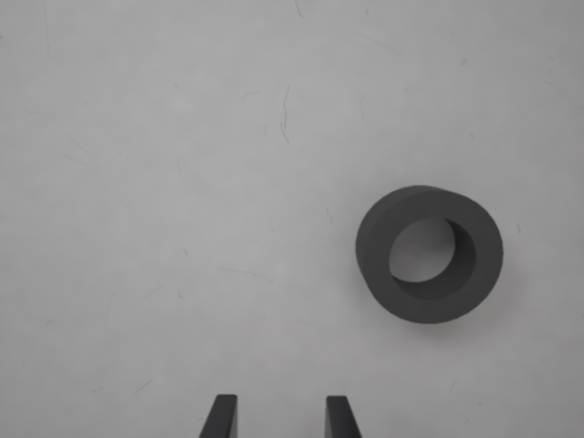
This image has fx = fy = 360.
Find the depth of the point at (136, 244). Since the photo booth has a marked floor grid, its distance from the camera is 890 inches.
I think there's been a mix-up: it looks like 6.2 inches, not 890 inches.
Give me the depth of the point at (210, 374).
The camera is 6.6 inches from the point at (210, 374).
